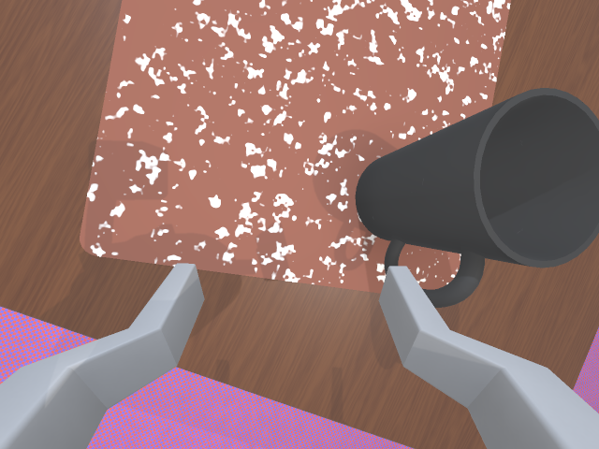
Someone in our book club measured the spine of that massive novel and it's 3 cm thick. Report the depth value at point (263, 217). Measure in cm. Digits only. 19
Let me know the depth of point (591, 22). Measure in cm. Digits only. 25
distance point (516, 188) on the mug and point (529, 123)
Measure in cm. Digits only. 4
